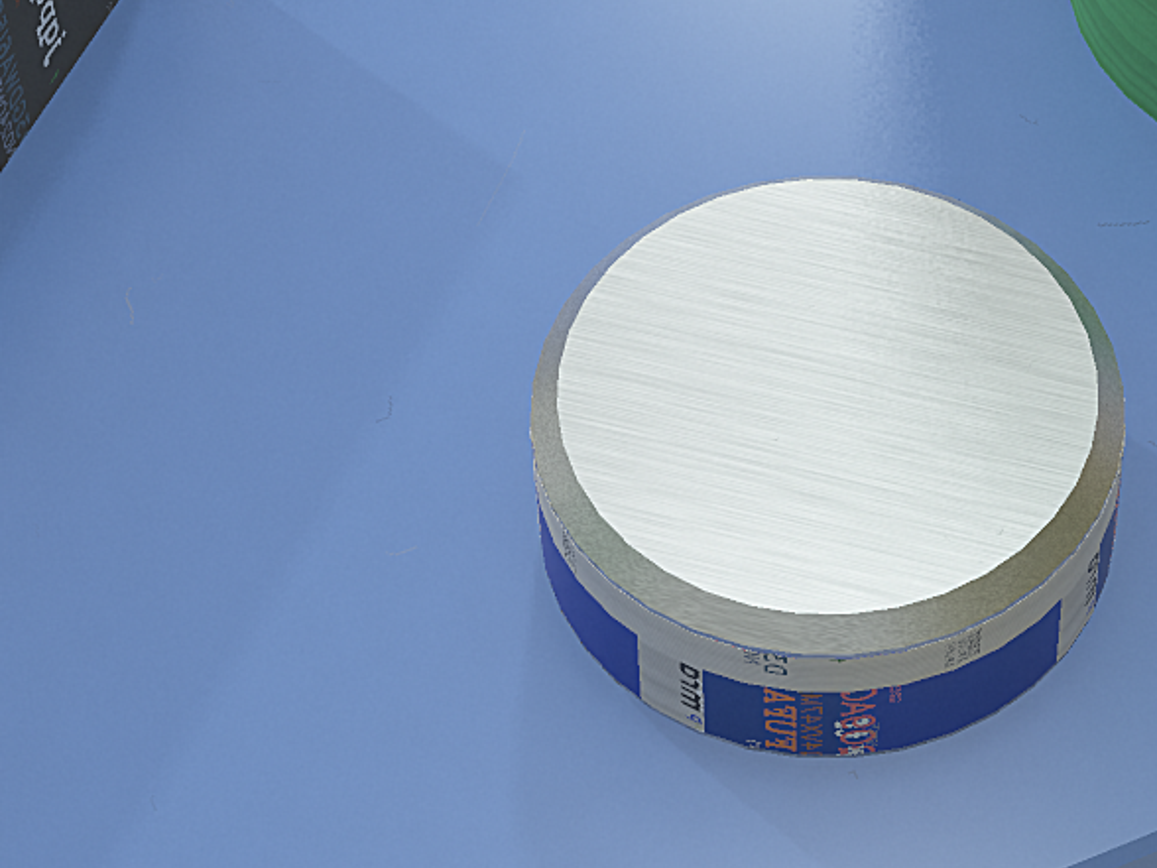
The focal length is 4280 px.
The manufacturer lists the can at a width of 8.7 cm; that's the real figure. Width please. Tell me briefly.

According to the information above, 8.7 cm.

